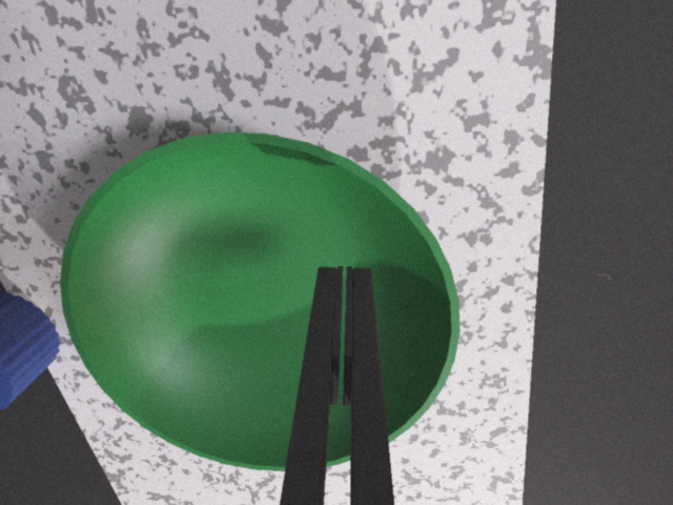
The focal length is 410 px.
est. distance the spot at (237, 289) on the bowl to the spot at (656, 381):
20 cm
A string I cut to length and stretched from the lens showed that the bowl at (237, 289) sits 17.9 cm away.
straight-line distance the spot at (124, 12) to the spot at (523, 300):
18.8 cm
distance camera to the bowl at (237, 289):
17.9 cm
